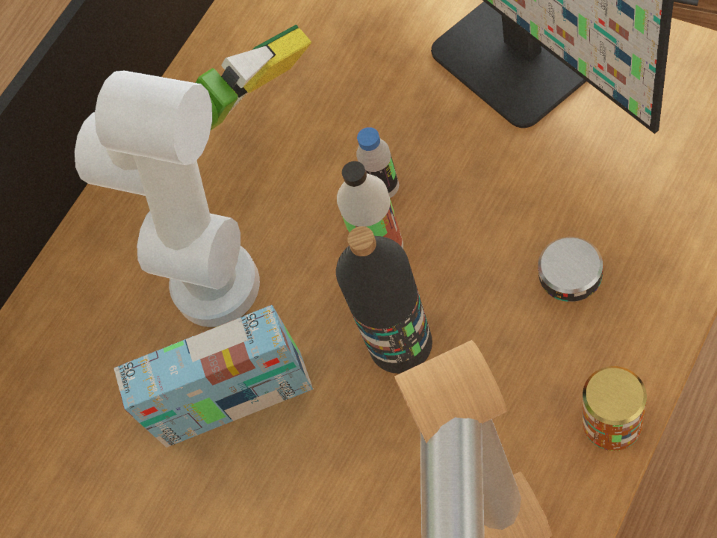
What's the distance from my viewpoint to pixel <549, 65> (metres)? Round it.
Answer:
approximately 1.7 metres
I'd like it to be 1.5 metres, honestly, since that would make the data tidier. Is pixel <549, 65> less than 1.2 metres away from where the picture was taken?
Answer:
nope
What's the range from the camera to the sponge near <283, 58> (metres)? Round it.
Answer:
approximately 1.6 metres
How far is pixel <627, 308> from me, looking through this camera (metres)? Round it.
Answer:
approximately 1.5 metres
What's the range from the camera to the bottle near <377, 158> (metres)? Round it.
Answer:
approximately 1.5 metres
